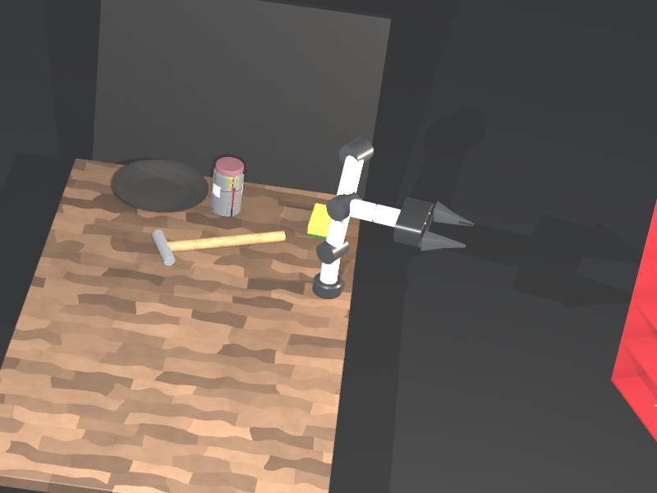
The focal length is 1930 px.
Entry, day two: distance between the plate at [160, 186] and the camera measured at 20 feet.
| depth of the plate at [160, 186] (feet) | 20 |
